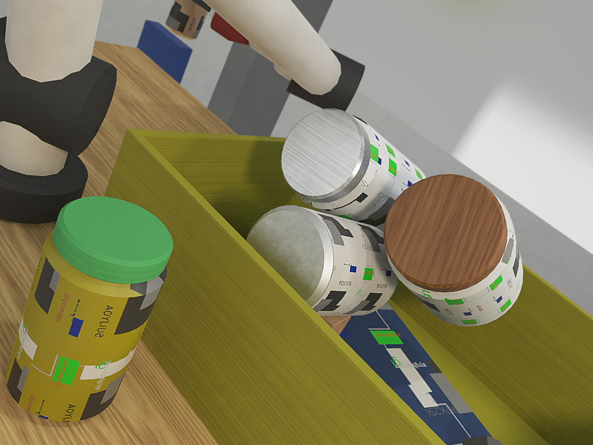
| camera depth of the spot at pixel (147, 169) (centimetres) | 41 |
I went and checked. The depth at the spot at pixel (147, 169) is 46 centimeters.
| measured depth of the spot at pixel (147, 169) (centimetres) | 46 |
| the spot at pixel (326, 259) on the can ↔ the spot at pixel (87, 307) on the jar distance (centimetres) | 17 |
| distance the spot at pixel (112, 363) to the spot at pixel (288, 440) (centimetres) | 12 |
